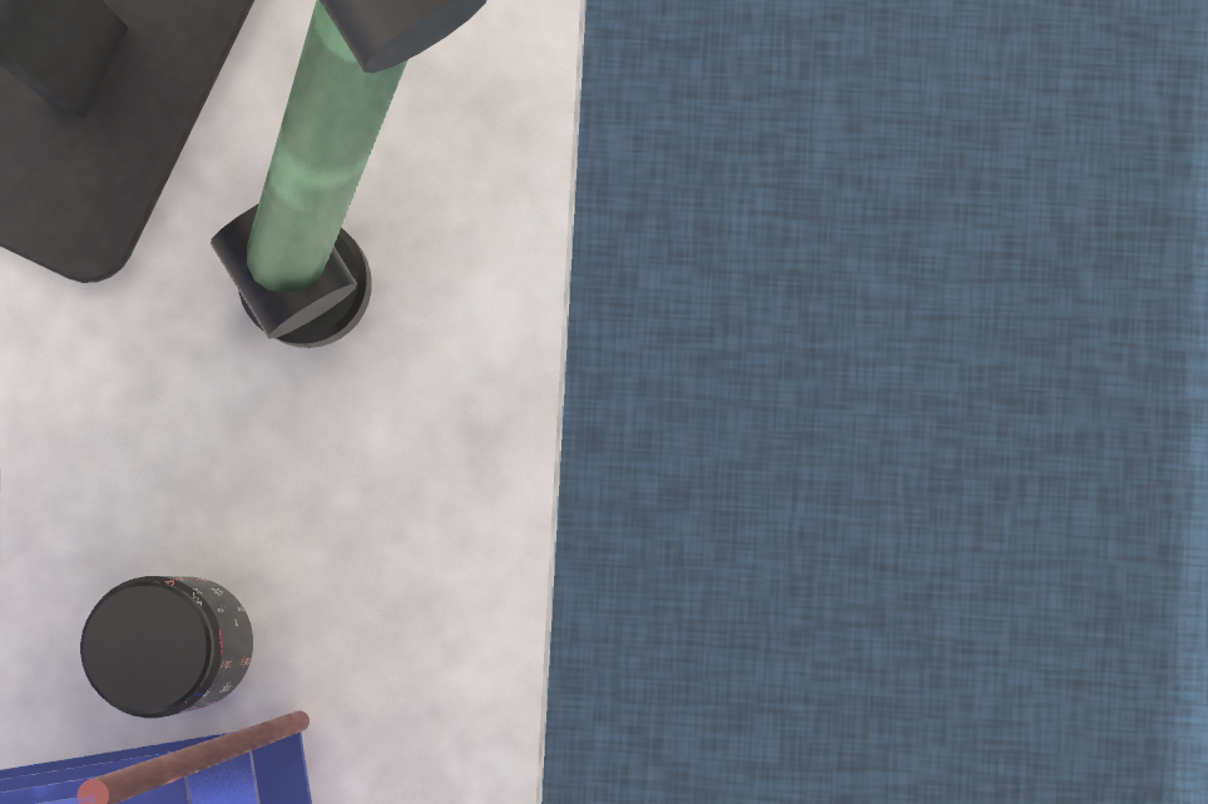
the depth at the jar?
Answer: 1.48 m.
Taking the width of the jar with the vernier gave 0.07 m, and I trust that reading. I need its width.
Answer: 0.07 m.
